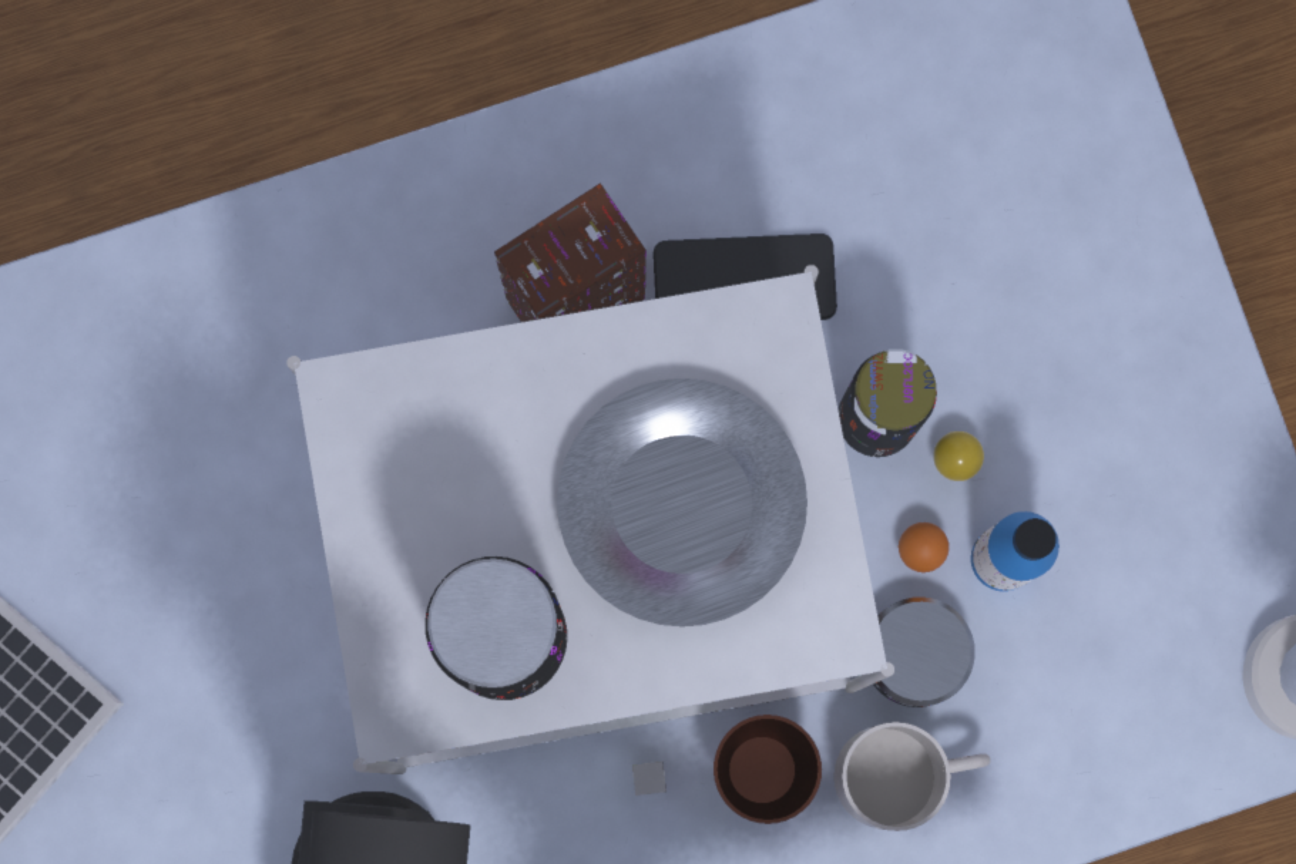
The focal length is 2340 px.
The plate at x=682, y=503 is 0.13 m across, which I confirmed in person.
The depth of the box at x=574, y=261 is 1.33 m.
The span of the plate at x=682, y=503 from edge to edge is 0.13 m.
